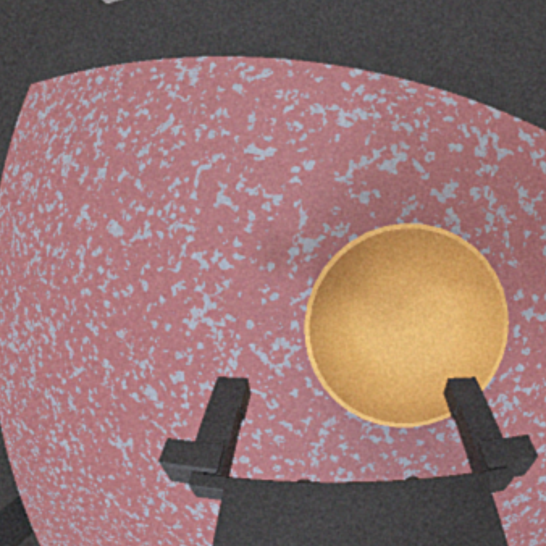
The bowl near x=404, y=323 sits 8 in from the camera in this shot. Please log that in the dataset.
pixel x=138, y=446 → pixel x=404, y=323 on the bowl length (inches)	10
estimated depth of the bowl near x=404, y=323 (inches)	8
